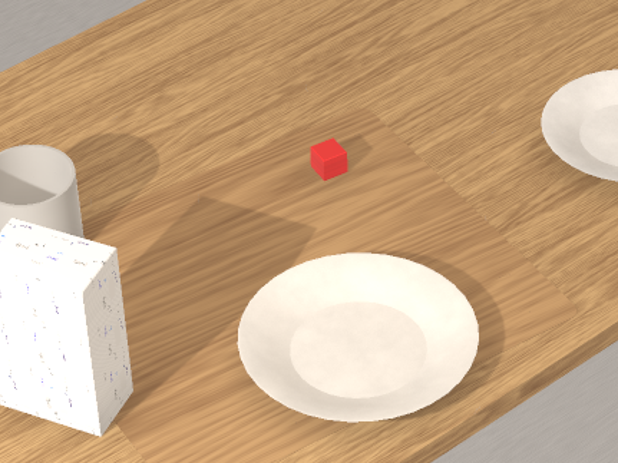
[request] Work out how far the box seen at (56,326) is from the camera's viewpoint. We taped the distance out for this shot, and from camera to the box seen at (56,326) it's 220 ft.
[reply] 220 ft can't be right. It looks like about 6.5 ft.
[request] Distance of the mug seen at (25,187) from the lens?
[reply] 7.3 ft.
